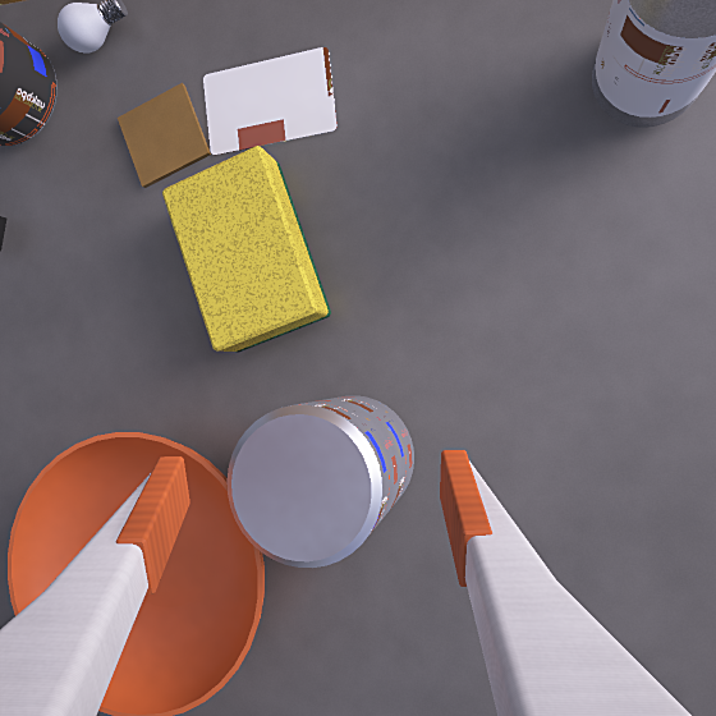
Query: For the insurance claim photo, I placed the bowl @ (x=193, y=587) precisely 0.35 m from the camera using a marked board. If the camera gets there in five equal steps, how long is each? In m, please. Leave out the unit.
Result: 0.07
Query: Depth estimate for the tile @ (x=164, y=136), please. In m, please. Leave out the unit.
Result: 0.36
